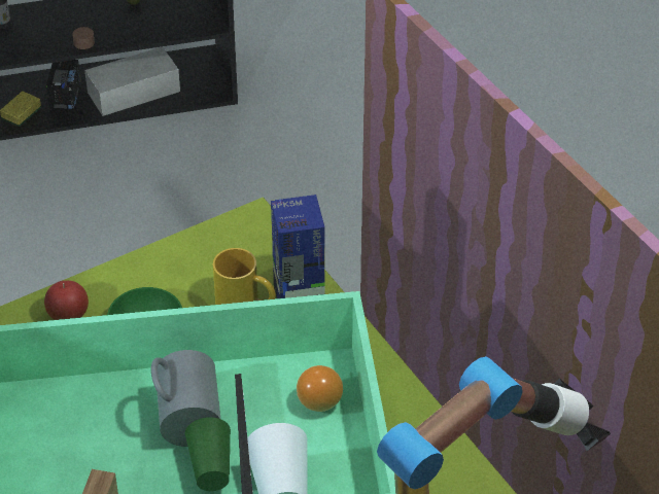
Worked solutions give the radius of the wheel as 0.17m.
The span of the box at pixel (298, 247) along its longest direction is 0.17m.
